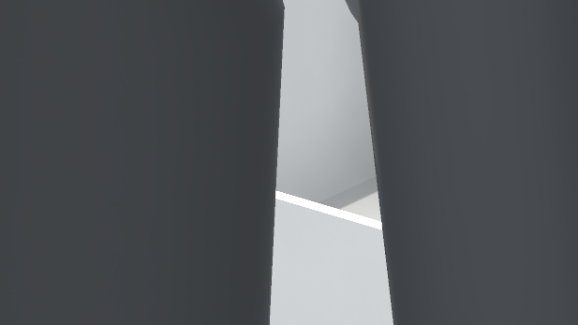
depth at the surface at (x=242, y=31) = 87 cm
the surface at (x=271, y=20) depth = 88 cm
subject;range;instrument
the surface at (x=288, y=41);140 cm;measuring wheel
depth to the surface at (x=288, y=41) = 140 cm
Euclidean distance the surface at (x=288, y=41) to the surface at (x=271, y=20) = 51 cm
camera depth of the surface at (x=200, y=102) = 87 cm
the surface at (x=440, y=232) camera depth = 76 cm
